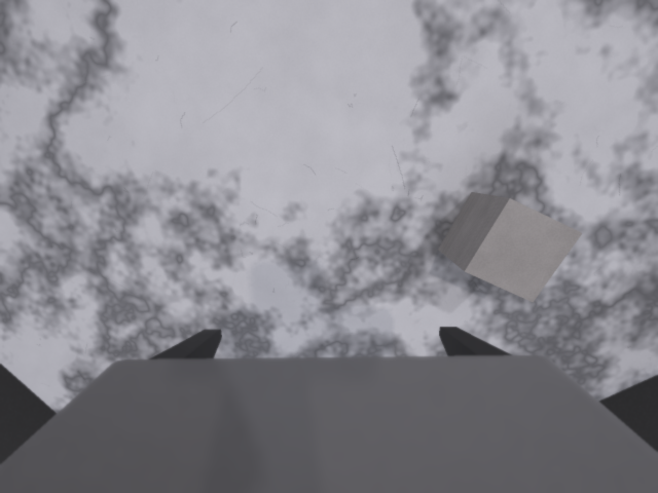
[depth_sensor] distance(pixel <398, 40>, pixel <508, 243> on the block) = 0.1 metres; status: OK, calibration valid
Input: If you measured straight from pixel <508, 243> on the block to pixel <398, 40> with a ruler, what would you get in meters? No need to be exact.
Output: 0.1
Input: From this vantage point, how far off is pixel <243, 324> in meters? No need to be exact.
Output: 0.17
